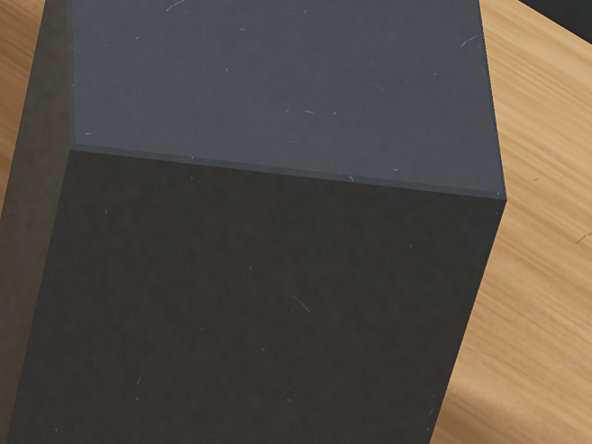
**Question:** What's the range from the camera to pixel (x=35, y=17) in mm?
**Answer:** Looks like 826mm.

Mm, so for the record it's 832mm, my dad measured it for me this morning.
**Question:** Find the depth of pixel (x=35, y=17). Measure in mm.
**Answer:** The camera is 832mm from pixel (x=35, y=17).

